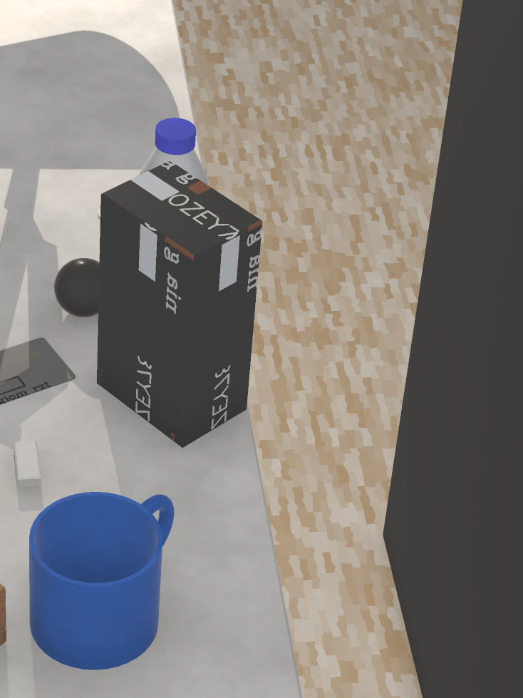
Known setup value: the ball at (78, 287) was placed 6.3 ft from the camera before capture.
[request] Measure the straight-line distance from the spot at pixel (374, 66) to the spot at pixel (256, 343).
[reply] 3.4 ft
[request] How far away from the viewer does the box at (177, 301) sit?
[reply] 5.7 ft from the camera.
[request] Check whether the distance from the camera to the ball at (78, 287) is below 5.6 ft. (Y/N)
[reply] N
